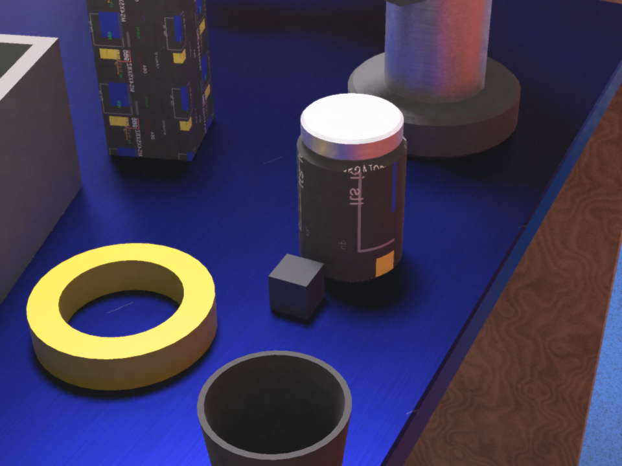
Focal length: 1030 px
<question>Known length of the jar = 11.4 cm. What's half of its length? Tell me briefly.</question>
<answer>That would be 5.7 cm.</answer>
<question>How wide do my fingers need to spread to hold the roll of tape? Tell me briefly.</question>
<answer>10.3 cm wide.</answer>
